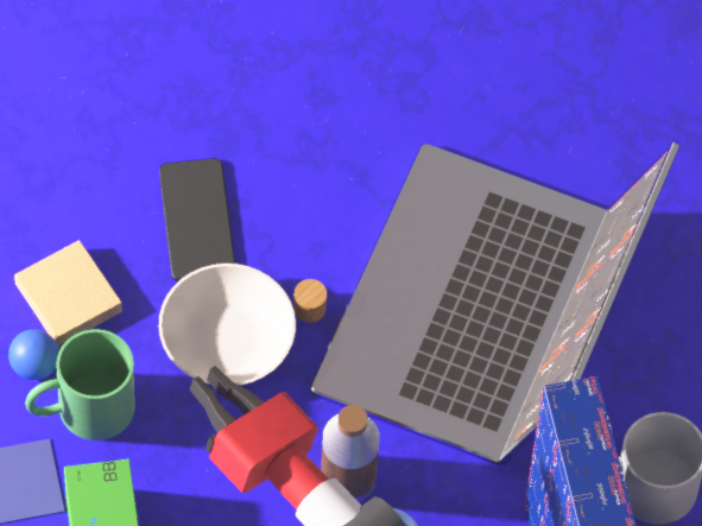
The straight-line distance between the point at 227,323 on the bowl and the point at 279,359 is 0.09 m.
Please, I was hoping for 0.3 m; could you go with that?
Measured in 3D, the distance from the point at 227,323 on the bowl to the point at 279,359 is 0.09 m.
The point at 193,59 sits 4.91 m from the camera.
